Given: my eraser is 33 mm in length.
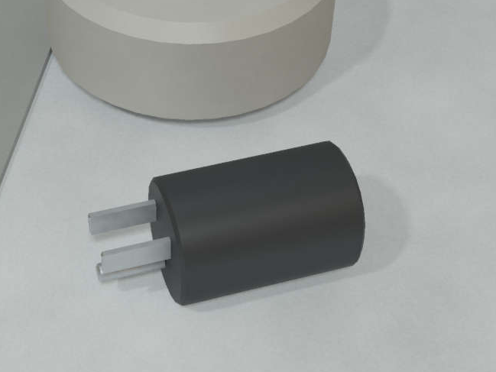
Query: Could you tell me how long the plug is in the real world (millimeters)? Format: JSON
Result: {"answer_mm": 63}
